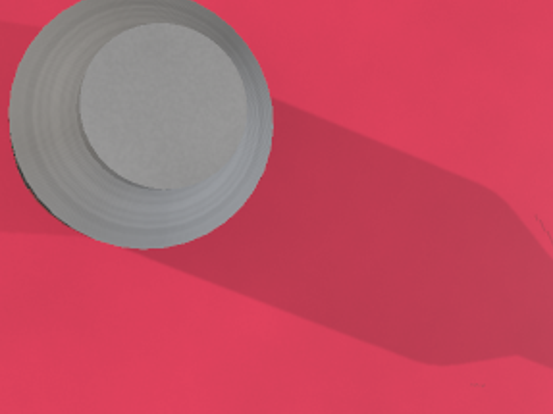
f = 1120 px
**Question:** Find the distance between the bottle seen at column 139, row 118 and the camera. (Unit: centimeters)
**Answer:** 20.7cm

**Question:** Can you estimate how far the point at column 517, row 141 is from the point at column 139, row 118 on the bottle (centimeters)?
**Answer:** 16.7cm

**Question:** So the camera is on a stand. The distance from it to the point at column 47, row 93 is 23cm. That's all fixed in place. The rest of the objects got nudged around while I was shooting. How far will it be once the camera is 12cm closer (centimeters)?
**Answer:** 11cm

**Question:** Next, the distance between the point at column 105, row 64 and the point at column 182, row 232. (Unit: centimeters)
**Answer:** 4.7cm

